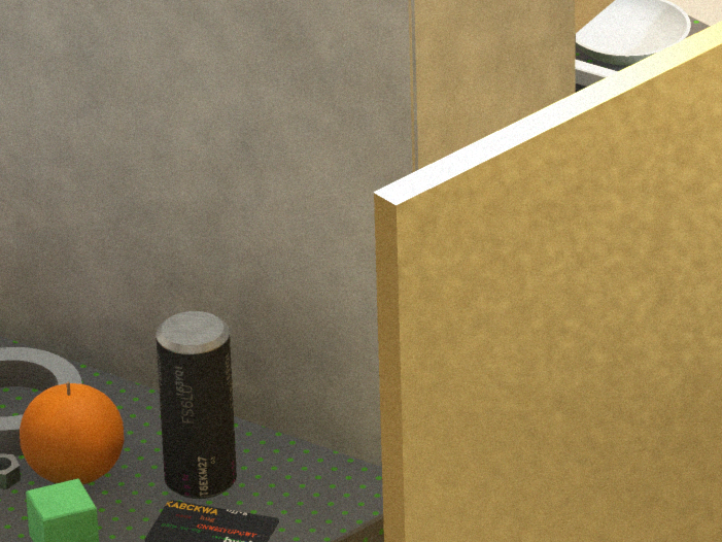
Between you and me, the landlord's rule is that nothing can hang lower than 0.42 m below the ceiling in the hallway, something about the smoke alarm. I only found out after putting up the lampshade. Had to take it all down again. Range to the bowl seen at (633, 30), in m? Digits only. 4.09
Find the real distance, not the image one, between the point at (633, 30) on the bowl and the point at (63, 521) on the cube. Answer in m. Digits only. 0.86
